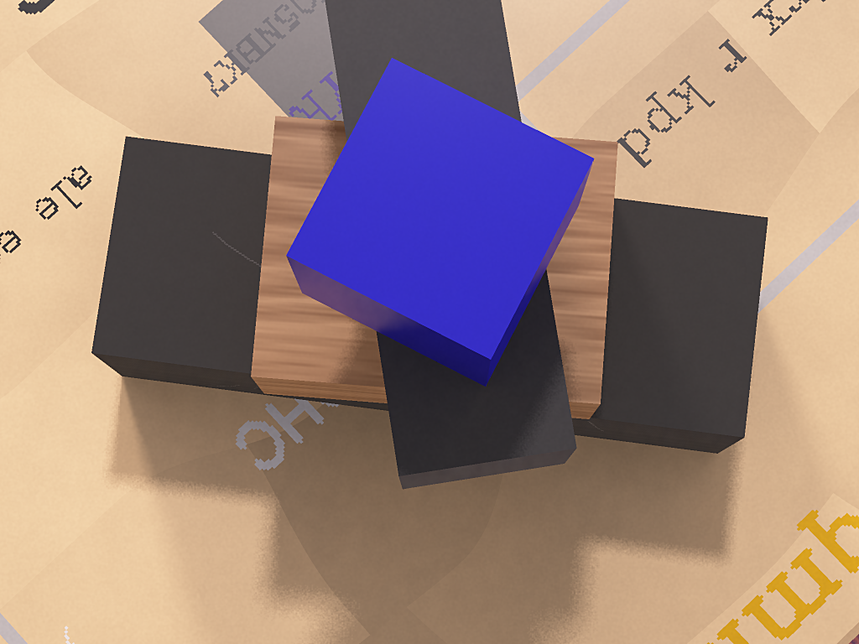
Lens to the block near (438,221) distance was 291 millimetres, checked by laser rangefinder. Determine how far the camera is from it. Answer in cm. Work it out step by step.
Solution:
Distance from the camera = 29.1 cm, as given
So the depth is 29.1 cm.
